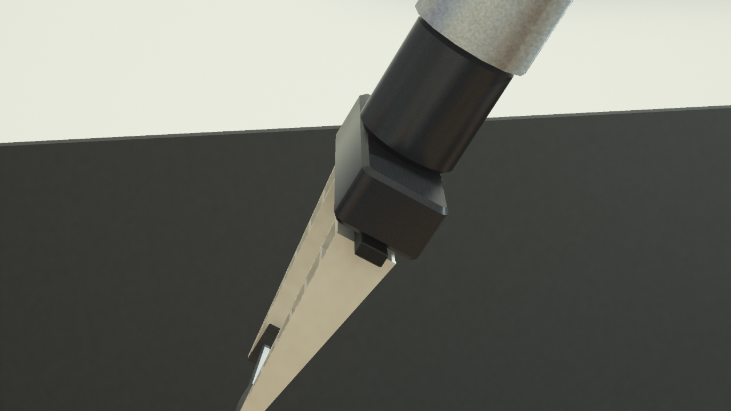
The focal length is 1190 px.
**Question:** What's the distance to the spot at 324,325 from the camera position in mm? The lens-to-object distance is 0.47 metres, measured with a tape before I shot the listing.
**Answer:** 470

